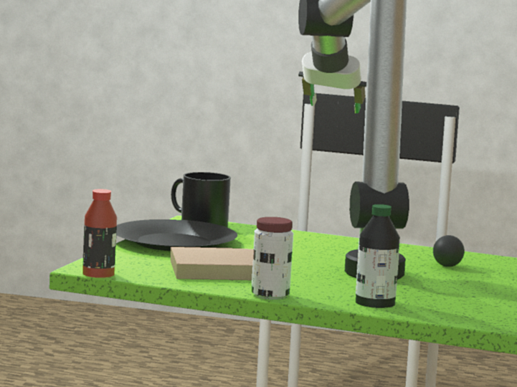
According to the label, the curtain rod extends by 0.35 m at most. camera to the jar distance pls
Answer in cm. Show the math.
True span ≈ 6.2 cm
Edge pixels: (253, 257), (291, 259)
Span in pixels = √((291 − 253)² + (259 − 257)²) = 38 px
Focal length ≈ 1730 px
Depth = focal length × true span / span in pixels = 1730 × 6.2 / 38 = 282.3 cm
